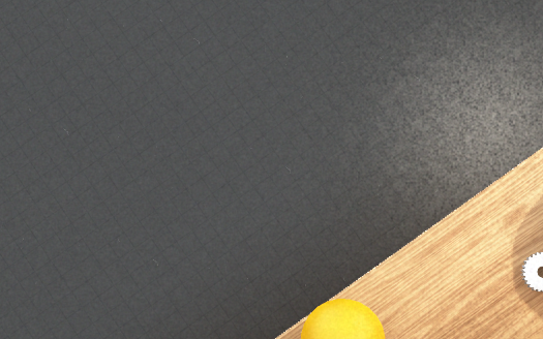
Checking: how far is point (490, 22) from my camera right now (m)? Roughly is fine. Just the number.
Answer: 1.8
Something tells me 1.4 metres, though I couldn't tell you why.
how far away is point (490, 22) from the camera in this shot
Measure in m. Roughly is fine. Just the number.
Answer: 1.8
